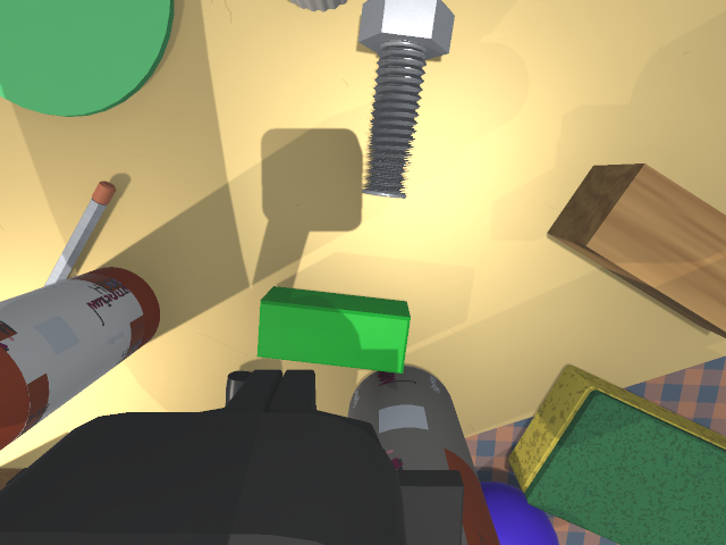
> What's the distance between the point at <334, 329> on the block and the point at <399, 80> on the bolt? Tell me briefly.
About 10.4 cm.
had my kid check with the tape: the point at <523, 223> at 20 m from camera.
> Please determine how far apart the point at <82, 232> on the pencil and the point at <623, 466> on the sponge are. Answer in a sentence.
The distance is about 26.5 cm.
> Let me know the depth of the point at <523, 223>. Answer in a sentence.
About 20 cm, going by the photo. Is 20 m a typo?
